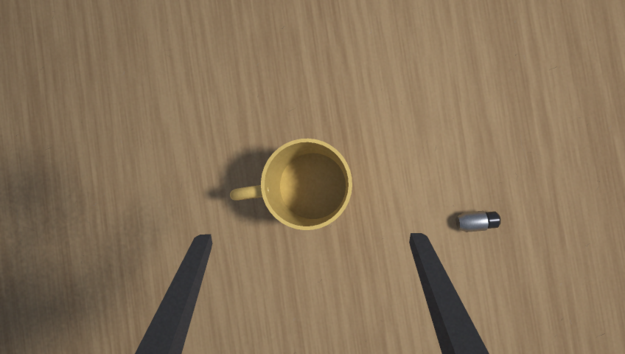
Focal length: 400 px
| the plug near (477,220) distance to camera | 394mm. |
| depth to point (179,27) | 441mm. |
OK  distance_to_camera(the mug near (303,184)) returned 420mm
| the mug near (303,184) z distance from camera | 420mm. |
